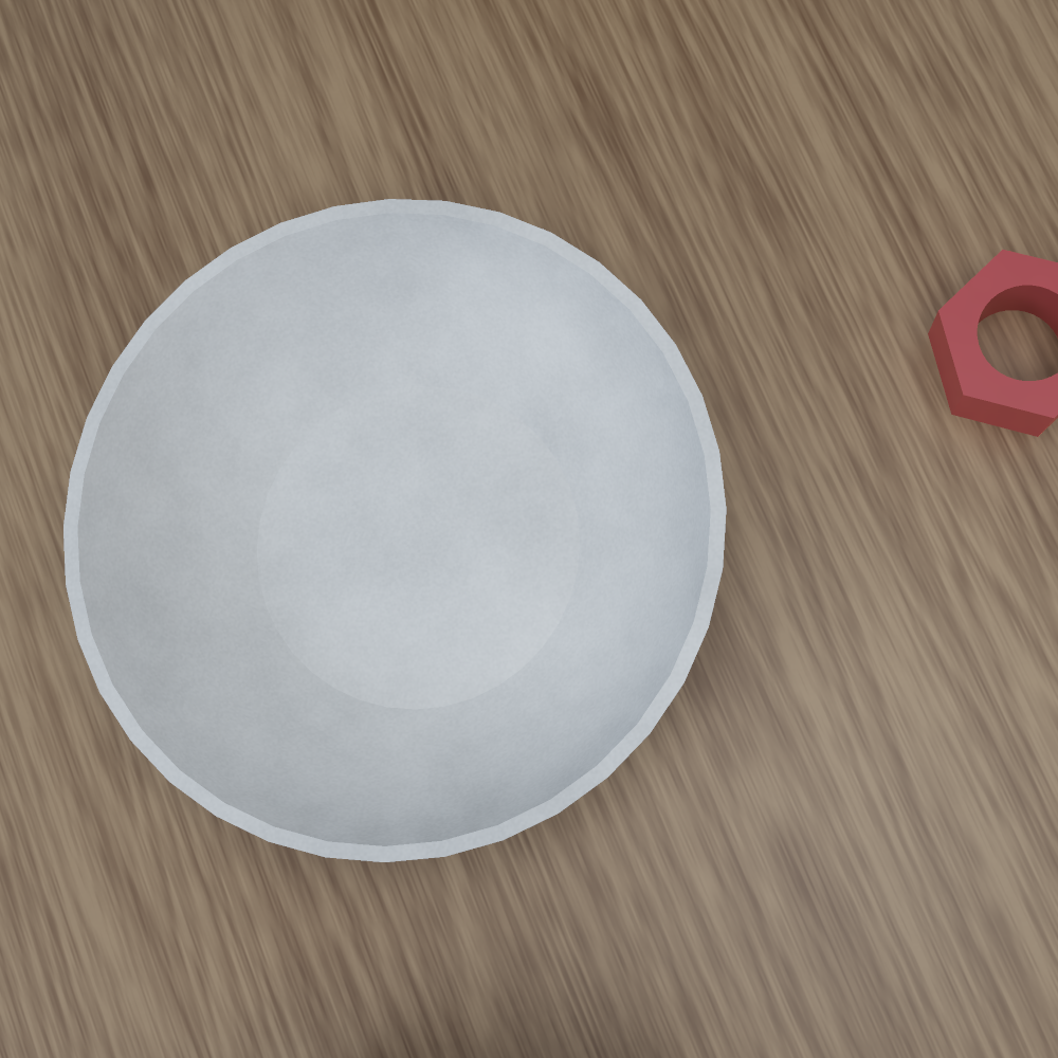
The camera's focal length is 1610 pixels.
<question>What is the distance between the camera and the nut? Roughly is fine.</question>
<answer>33 centimetres</answer>
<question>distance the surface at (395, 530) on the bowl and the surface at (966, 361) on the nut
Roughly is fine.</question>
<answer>13 centimetres</answer>
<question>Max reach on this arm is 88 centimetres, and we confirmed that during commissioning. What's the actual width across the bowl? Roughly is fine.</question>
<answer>13 centimetres</answer>
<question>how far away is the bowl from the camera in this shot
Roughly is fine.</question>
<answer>35 centimetres</answer>
